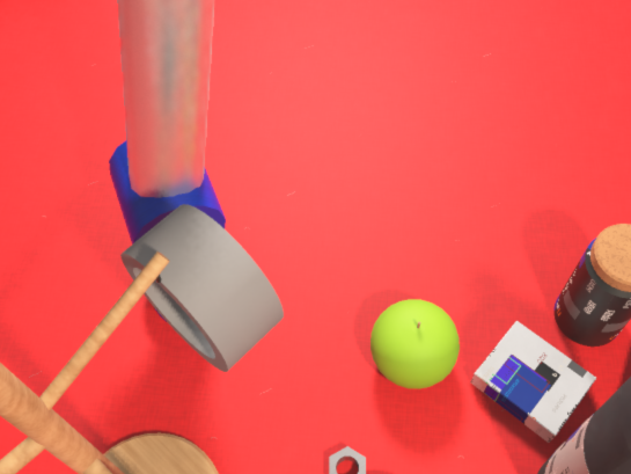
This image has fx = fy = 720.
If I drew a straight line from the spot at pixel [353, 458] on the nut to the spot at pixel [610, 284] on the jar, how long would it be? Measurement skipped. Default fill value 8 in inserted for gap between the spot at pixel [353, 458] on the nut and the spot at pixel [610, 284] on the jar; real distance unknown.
~11 in
